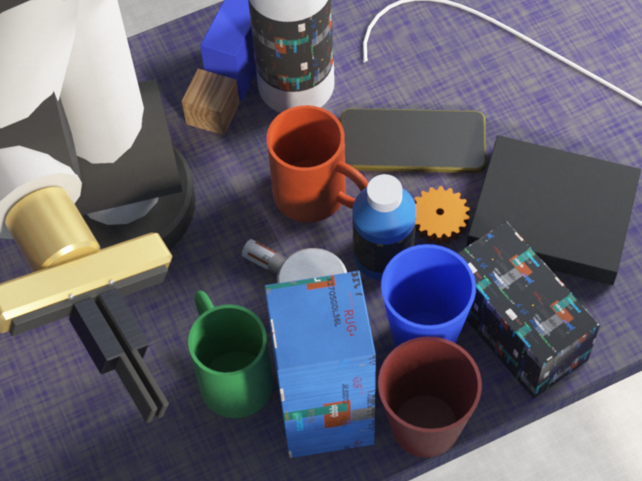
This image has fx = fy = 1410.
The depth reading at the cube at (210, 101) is 136 centimeters.
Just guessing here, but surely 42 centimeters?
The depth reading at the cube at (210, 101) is 136 centimeters.
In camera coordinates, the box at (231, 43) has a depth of 134 centimeters.
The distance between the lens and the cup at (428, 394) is 124 centimeters.
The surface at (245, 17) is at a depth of 136 centimeters.
